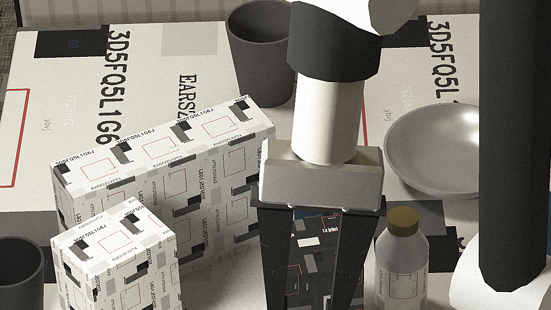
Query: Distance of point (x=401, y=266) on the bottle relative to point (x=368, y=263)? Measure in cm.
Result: 13 cm
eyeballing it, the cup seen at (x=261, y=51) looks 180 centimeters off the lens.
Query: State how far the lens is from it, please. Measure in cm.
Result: 187 cm
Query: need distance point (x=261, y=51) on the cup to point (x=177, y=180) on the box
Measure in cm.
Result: 28 cm
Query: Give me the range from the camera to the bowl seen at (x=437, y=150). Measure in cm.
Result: 186 cm
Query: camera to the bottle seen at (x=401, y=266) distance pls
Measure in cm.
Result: 161 cm
